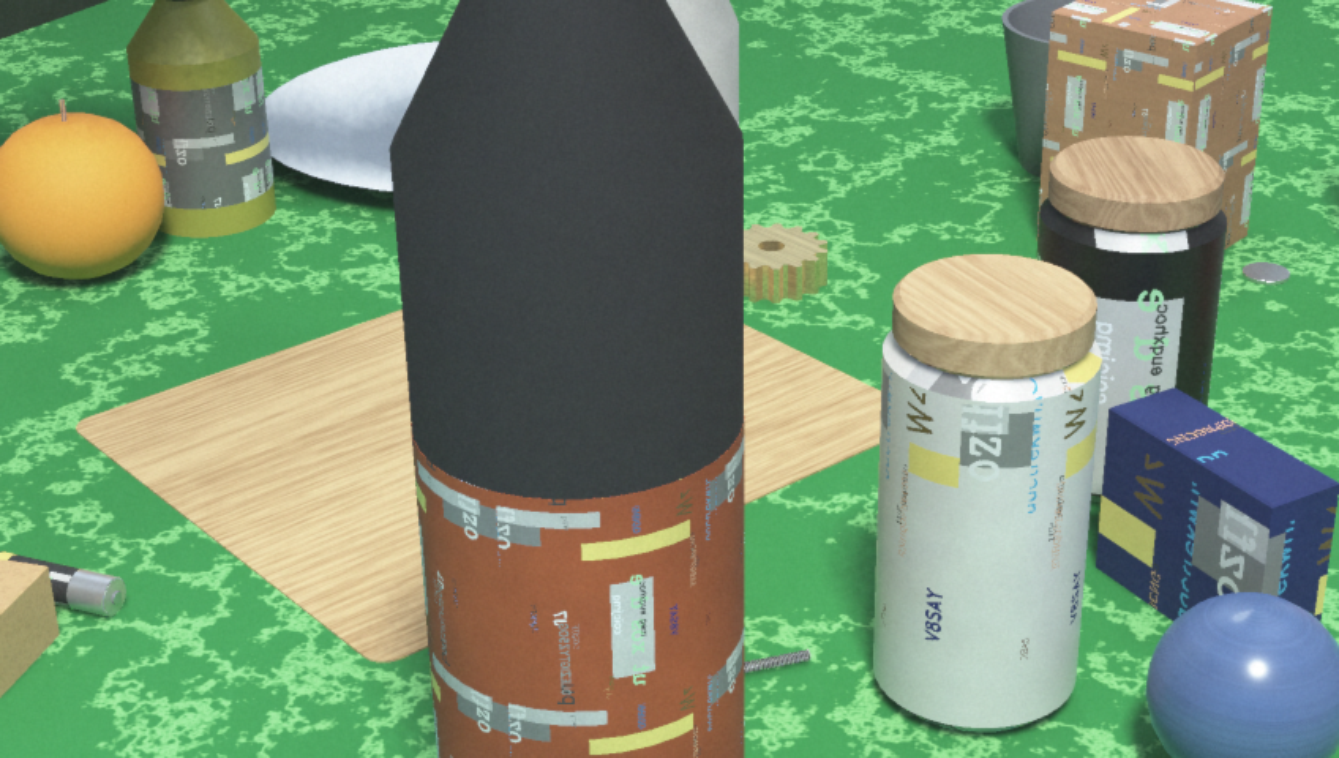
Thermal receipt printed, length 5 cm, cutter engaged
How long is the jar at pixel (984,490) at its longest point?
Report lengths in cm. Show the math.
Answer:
Distance from the camera ≈ 70.4 cm
Endpoints: (971, 730), (997, 255)
Size in pixels = √((997 − 971)² + (730 − 255)²) = 476 px
Focal length ≈ 2220 px
True size = distance from the camera × size in pixels / focal length = 70.4 × 476 / 2220 = 15.1 cm
